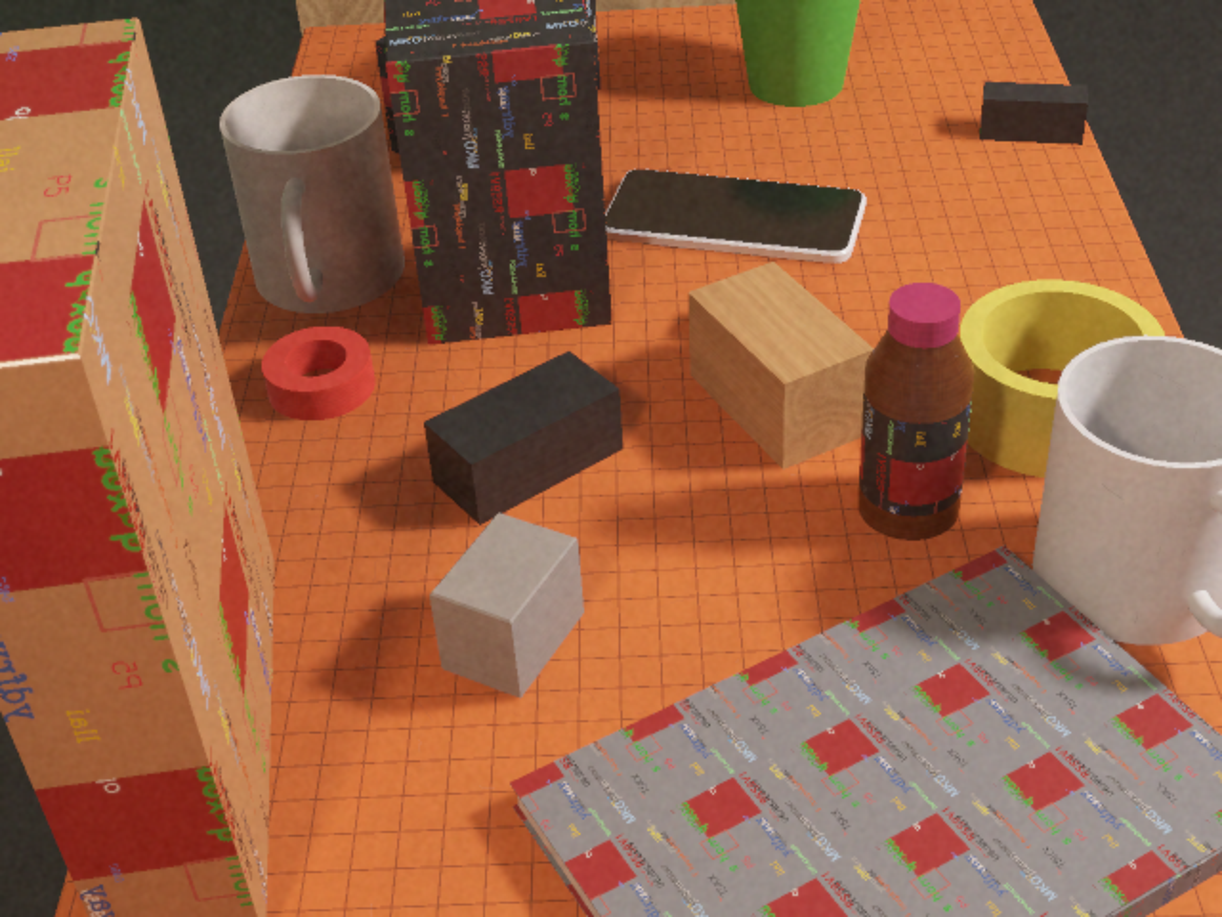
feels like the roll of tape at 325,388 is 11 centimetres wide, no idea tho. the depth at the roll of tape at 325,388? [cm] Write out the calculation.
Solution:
True size ≈ 5.5 cm
Edges: (265, 384), (372, 362)
Size in the image = sqrt((372 - 265)^2 + (384 - 362)^2) = 109 px
Focal length ≈ 1710 px
Depth = focal length * true size / size in the image = 1710 * 5.5 / 109 = 86.3 cm
